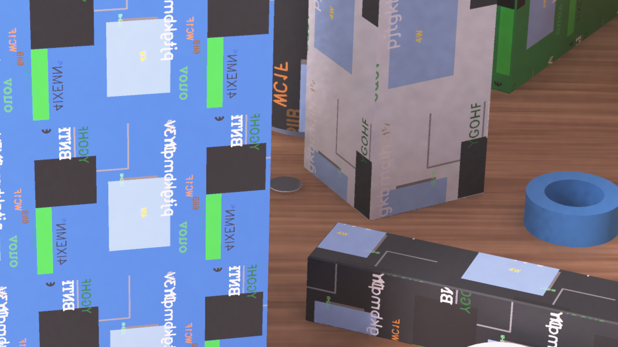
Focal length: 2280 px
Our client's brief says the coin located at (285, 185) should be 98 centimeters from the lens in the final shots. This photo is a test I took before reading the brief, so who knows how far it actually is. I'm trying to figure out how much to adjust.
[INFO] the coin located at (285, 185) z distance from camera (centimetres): 125.4
